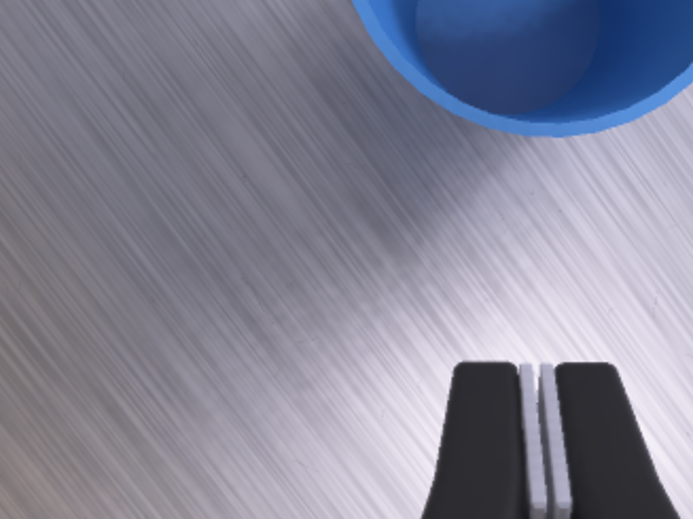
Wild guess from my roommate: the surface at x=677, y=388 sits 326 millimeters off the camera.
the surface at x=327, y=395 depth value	283 millimeters
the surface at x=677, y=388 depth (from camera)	273 millimeters
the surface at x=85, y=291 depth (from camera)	288 millimeters
